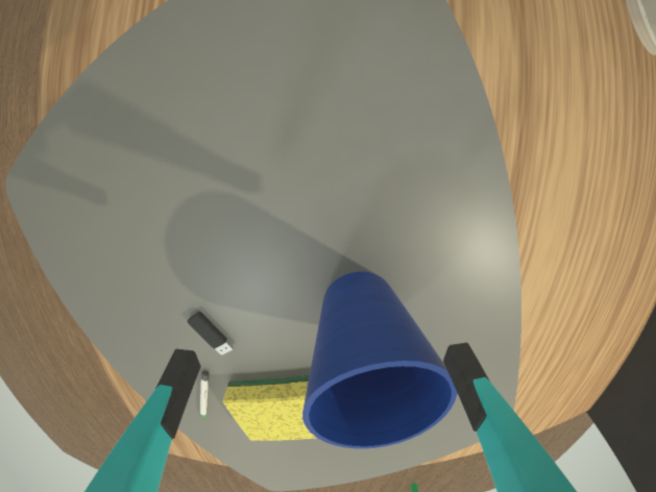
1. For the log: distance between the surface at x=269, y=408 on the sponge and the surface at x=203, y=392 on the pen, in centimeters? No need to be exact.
7
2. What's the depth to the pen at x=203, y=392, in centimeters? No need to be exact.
23
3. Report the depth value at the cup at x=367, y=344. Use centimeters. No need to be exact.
11
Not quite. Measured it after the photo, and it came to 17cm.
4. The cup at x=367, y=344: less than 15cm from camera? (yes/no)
No.
